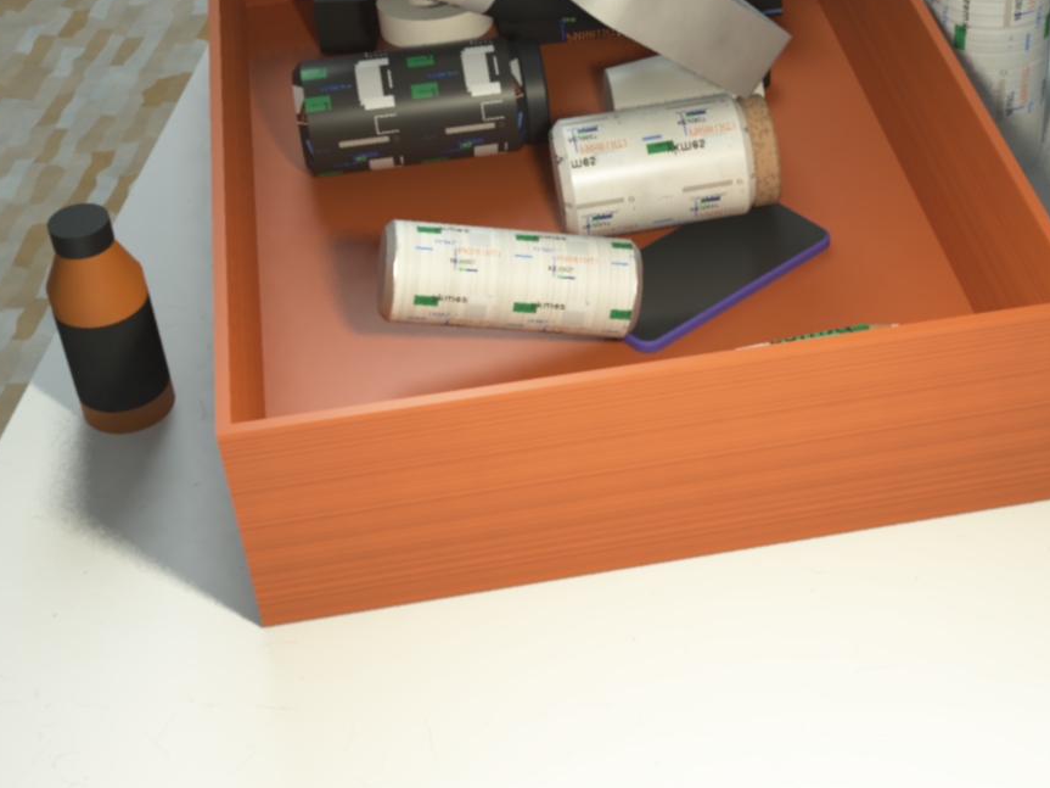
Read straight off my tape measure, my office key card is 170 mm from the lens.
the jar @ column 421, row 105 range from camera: 1168 mm
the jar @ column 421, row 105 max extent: 147 mm
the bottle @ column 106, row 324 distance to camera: 991 mm
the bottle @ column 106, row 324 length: 126 mm
